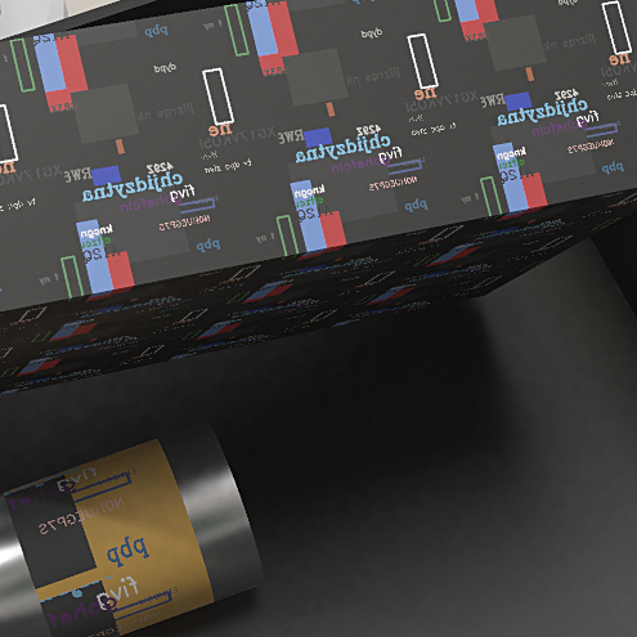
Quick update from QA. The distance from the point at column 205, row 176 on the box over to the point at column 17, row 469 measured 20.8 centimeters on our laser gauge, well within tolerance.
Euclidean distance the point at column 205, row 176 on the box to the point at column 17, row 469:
20.8 centimeters
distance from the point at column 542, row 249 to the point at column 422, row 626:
12.4 centimeters
